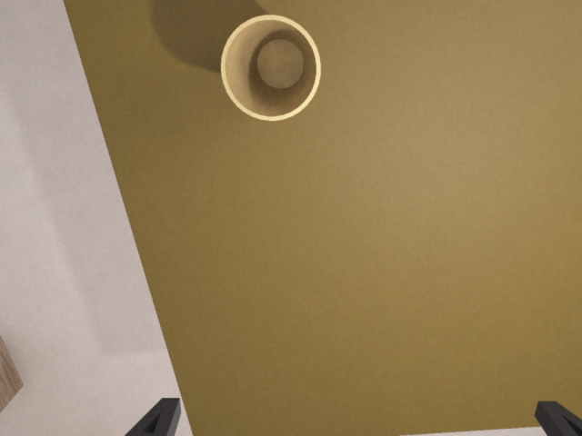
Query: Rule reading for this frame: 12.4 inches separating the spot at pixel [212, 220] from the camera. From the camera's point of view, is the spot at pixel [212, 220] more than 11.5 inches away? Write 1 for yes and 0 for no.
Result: 1
